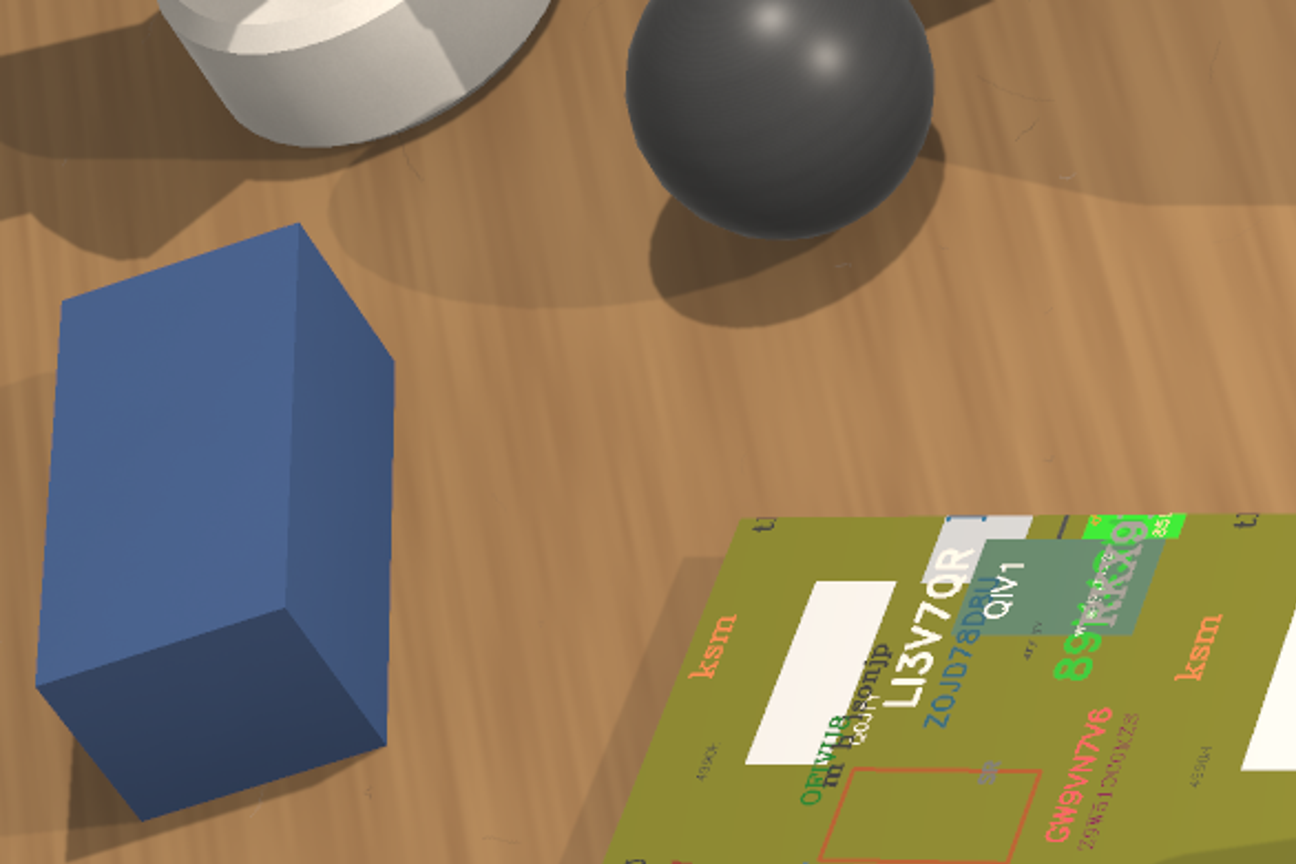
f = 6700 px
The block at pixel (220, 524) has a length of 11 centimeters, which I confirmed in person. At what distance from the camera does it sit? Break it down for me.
Physical span = 11.0 cm (your figure)
Edges: (209, 800), (221, 247)
Apparent span = sqrt((221 - 209)**2 + (800 - 247)**2) = 553 px
Depth = focal length * physical span / apparent span = 6700 * 11.0 / 553 = 133.3 cm
